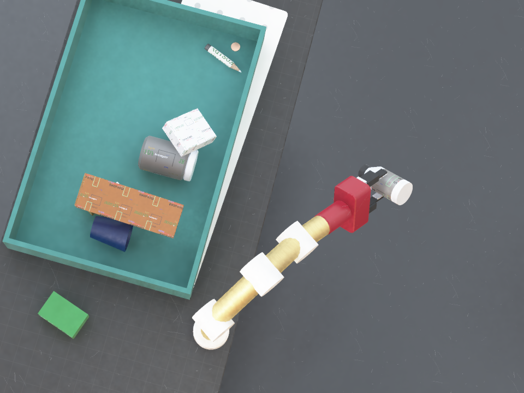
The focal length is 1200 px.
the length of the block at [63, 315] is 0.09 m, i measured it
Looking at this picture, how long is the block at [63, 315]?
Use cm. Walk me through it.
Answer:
Physical size = 9.0 cm (your figure)
No estimate is needed, so the answer is 9.0 cm.
